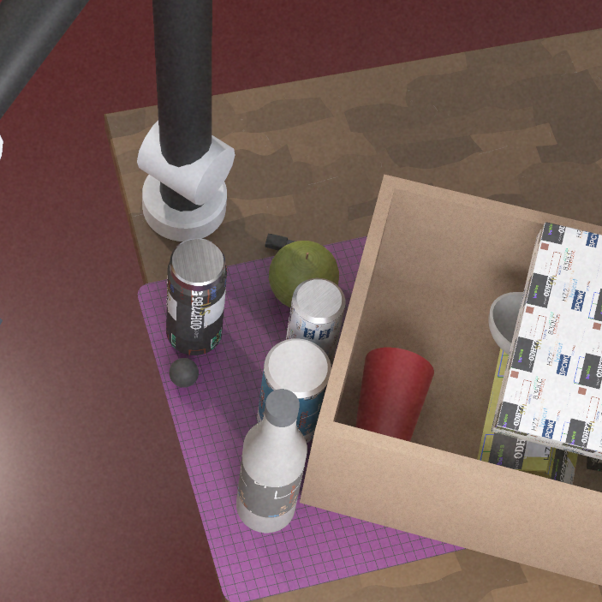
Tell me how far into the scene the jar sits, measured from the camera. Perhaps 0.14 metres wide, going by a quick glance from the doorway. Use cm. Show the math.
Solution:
Actual span ≈ 5.8 cm
Opposite edges: (167, 296), (225, 297)
Apparent span = √((225 − 167)² + (297 − 296)²) = 58 px
Focal length ≈ 1570 px
Depth = focal length × actual span / apparent span = 1570 × 5.8 / 58 = 157.0 cm
